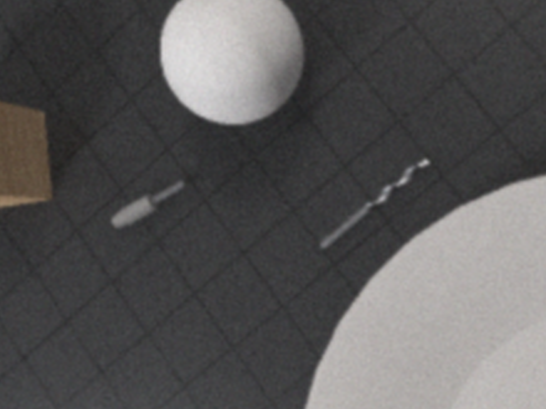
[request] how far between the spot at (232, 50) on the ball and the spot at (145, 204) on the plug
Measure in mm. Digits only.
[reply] 95
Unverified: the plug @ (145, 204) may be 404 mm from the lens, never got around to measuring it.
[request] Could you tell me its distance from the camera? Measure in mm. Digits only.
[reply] 383
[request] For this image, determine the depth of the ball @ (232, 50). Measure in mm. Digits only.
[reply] 319
